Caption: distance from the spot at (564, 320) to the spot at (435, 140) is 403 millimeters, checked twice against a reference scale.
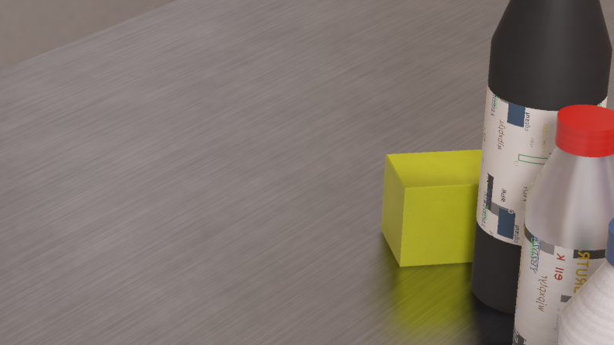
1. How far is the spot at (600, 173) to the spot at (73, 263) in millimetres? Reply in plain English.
299 millimeters
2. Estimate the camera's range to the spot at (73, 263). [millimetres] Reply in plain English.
That's 962 millimeters.
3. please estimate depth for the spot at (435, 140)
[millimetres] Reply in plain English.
1122 millimeters.
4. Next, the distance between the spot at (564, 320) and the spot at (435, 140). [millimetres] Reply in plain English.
You said it's 403 millimeters.
